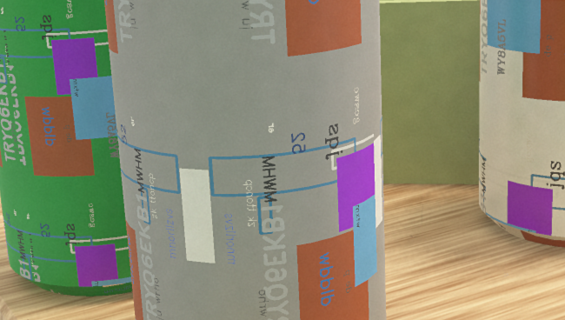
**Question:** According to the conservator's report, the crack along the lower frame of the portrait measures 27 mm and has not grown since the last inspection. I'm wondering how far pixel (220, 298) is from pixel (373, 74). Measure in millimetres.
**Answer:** About 63 mm.

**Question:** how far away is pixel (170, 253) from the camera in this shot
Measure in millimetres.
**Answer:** It's 220 mm away.

